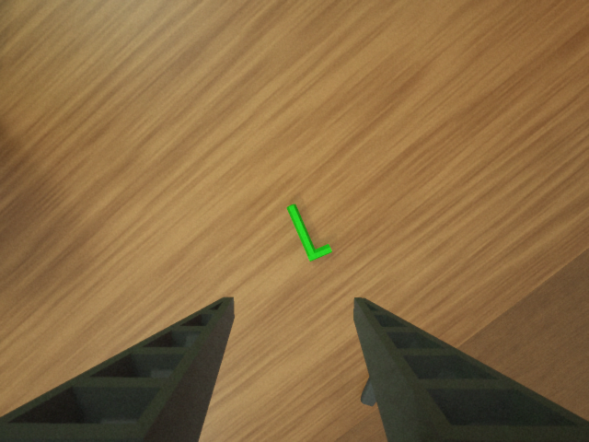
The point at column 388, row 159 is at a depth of 244 mm.
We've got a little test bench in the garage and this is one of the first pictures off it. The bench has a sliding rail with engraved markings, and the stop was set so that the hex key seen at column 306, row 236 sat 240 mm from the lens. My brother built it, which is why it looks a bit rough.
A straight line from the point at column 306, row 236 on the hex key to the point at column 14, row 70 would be 232 mm long.
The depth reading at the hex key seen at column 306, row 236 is 240 mm.
